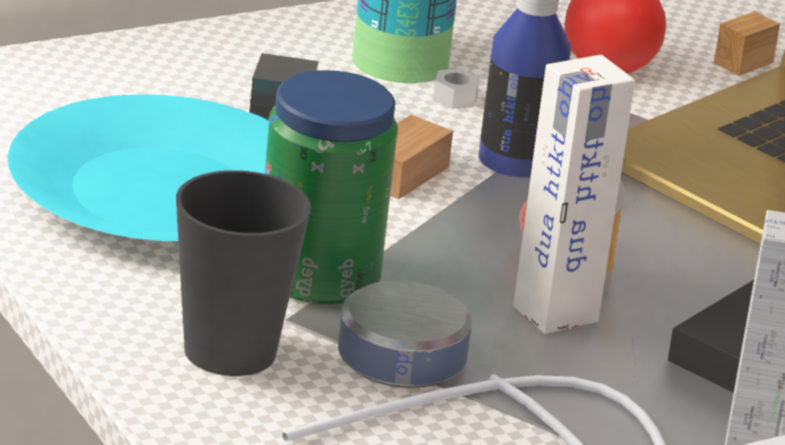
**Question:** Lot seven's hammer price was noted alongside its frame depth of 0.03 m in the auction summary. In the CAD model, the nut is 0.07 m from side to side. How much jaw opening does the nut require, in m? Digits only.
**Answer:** 0.07

